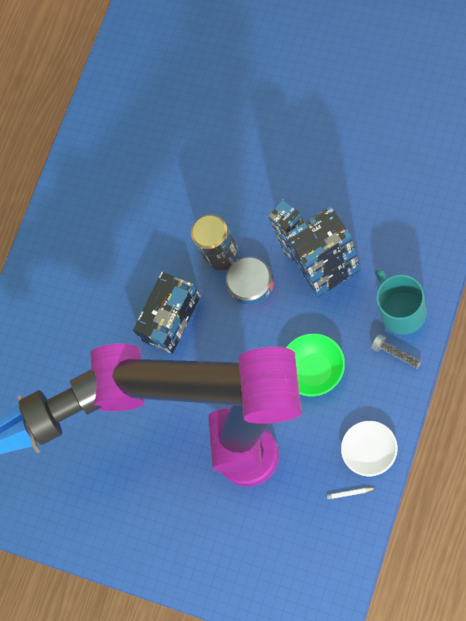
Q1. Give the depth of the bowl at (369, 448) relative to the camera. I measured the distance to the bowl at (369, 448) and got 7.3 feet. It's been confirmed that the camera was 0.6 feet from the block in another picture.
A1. 7.3 feet

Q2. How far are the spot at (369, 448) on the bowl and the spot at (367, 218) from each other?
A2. About 1.4 feet

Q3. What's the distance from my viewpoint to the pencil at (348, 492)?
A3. About 7.2 feet

